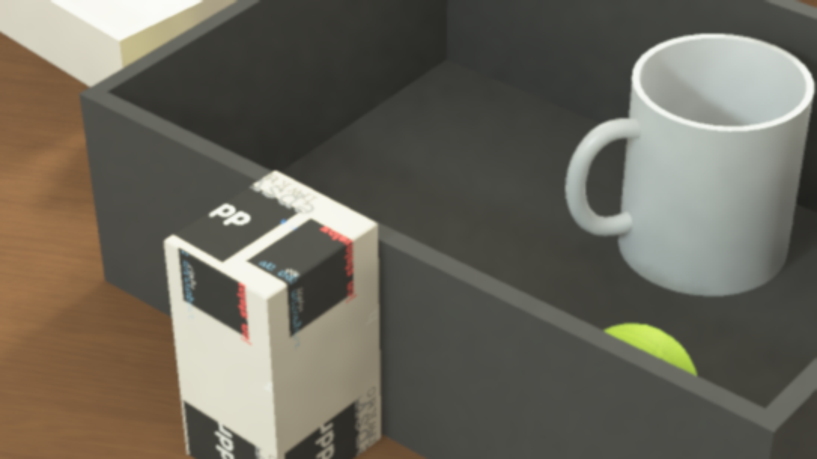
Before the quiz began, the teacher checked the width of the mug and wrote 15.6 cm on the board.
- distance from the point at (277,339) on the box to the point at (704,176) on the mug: 35.8 cm
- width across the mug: 15.6 cm
